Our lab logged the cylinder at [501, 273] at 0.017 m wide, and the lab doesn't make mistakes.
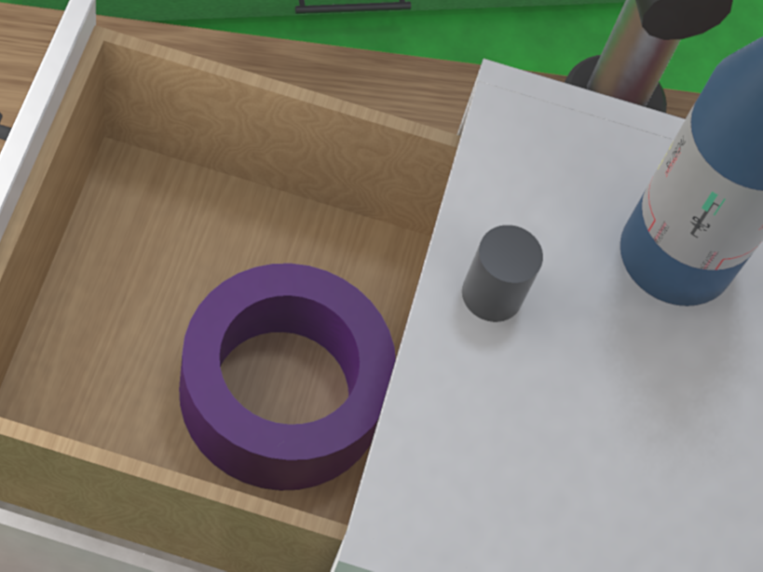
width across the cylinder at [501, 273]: 0.017 m.
